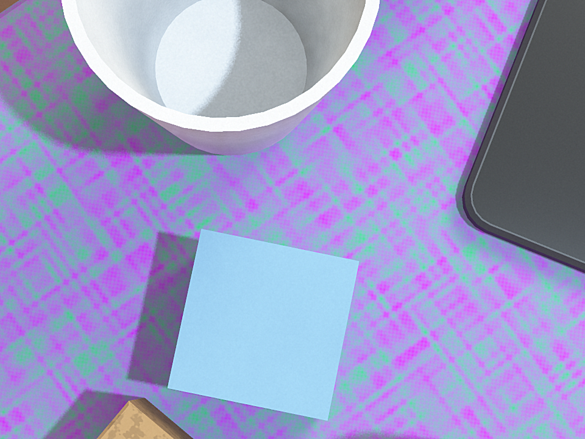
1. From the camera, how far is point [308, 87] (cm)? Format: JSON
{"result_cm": 38.1}
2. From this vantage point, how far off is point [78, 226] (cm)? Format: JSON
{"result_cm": 39.4}
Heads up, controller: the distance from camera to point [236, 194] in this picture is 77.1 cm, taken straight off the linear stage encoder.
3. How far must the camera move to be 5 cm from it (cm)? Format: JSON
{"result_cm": 72.1}
